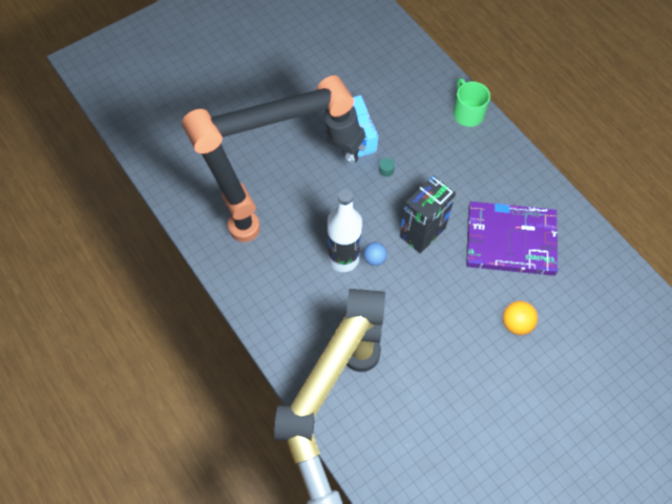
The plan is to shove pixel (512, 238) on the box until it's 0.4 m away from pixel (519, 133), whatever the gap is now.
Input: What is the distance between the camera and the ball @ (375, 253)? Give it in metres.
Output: approx. 1.8 m
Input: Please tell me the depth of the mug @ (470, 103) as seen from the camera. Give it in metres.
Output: approx. 2.1 m
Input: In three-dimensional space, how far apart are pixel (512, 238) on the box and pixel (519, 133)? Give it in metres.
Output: approx. 0.3 m
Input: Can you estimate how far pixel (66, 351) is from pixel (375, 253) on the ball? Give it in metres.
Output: approx. 1.2 m
